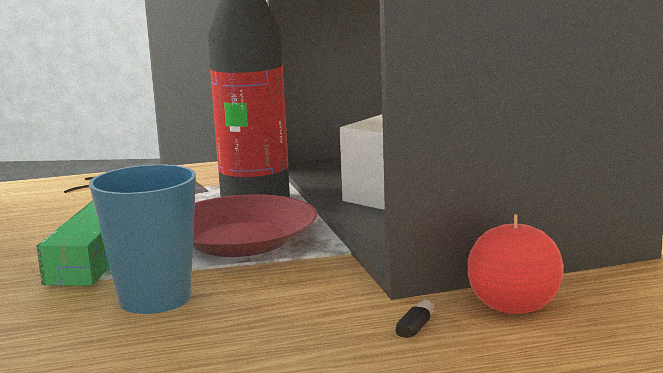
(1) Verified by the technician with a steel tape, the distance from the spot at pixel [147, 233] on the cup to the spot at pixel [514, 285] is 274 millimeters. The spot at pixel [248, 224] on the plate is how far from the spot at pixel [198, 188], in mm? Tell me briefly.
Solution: 157 millimeters
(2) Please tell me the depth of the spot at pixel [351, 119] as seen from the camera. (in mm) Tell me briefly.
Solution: Depth: 1108 millimeters.
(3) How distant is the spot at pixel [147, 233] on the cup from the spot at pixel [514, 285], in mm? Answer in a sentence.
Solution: I'll go with the given 274 millimeters.
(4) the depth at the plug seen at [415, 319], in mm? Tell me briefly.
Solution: 666 millimeters.
